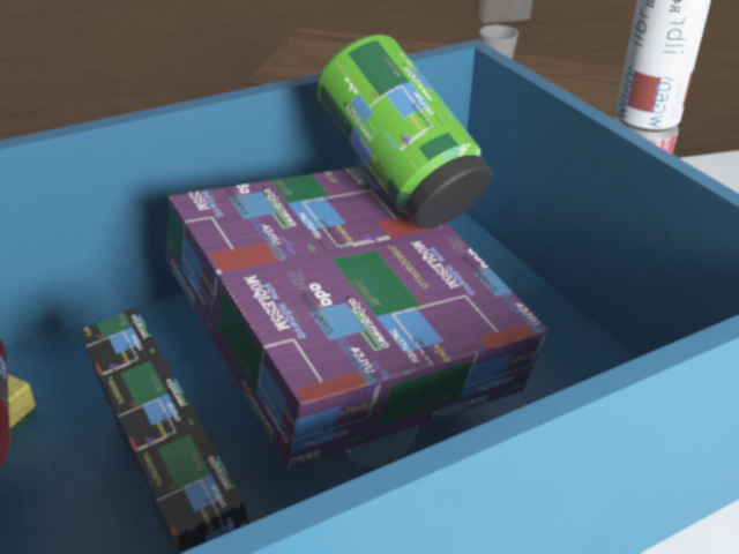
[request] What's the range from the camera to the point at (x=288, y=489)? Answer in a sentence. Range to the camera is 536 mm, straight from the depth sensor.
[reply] The camera sees the point at (x=288, y=489) at a depth of 536 mm.
